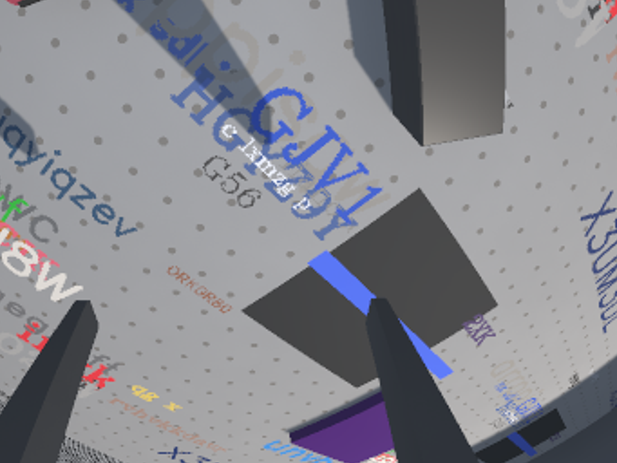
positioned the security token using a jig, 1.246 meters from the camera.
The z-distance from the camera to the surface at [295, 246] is 0.187 meters.
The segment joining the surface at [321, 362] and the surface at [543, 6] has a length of 0.221 meters.
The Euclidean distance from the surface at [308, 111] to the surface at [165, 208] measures 0.073 meters.
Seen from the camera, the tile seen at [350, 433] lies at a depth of 0.292 meters.
